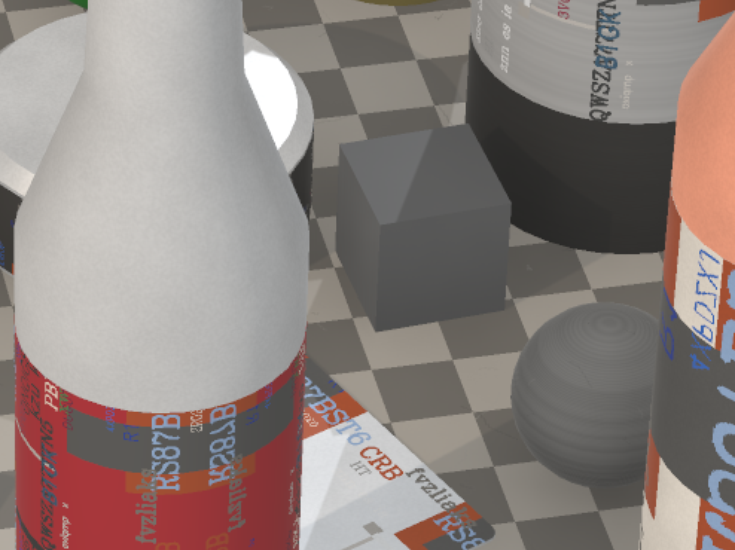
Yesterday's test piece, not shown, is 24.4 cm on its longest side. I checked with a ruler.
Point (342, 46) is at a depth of 137.6 cm.
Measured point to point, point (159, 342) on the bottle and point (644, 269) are 26.3 cm apart.
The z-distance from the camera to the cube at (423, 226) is 127 cm.
